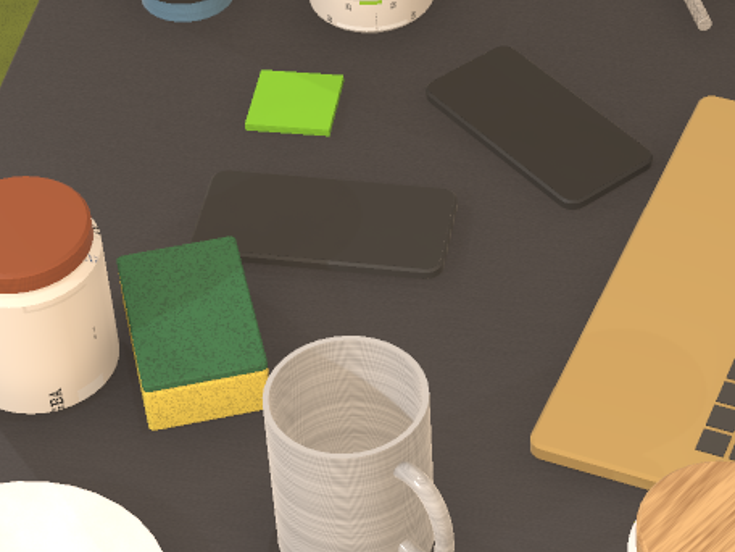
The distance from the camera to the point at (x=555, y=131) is 5 feet.
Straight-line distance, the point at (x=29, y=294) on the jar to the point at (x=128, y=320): 0.3 feet.
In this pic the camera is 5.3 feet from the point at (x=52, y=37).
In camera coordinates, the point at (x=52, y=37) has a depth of 5.3 feet.
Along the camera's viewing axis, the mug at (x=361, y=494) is 4 feet out.
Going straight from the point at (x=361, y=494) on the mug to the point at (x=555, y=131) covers 1.2 feet.
